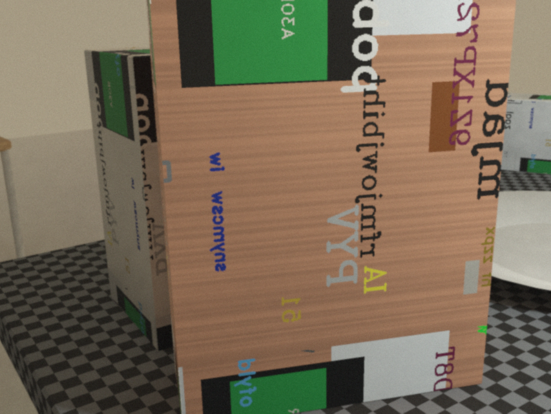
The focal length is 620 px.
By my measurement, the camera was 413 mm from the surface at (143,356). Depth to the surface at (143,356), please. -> 413 mm.
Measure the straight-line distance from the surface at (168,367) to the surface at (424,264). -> About 177 mm.
